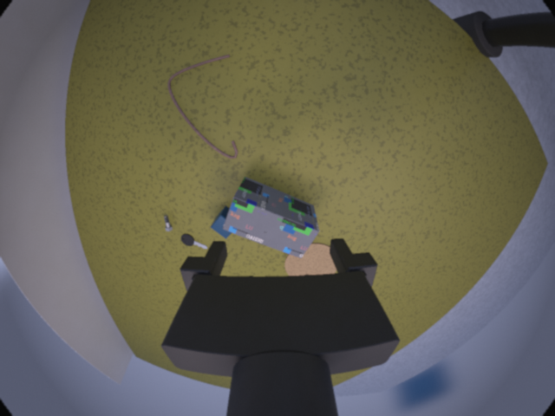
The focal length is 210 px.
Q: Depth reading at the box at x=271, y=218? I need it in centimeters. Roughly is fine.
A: About 25 cm
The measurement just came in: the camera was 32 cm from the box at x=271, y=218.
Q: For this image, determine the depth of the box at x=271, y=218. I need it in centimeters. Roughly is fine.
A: 32 cm
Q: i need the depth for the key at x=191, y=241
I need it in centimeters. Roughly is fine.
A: About 46 cm
